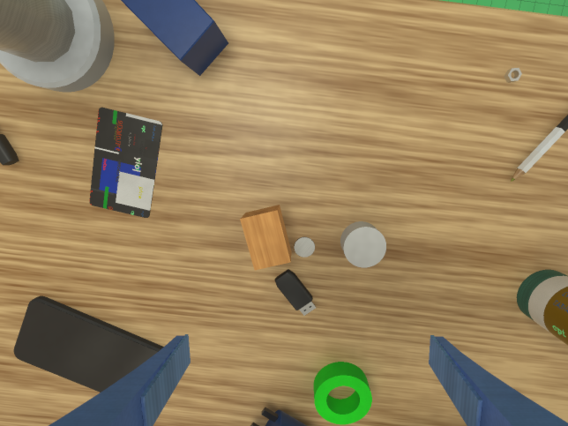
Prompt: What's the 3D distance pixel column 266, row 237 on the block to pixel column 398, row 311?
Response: 5.9 inches

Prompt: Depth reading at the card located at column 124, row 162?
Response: 10.6 inches

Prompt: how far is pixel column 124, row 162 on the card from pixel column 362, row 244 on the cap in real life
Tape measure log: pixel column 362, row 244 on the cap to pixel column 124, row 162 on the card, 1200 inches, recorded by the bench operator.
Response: Roughly 8.5 inches. The 1200 inches figure must have the wrong number or unit.

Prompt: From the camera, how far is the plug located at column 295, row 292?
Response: 10.8 inches

